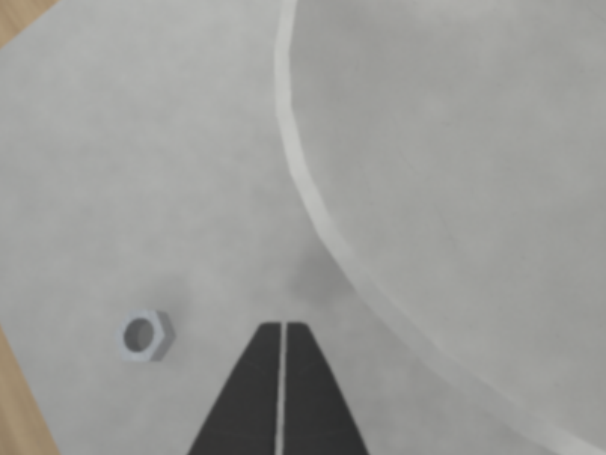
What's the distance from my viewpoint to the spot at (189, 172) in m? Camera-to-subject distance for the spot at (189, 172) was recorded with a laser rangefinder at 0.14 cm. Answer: It looks closer to 0.14 m, so I'd double-check that 0.14 cm.
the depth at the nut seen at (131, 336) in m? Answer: The depth is 0.126 m.
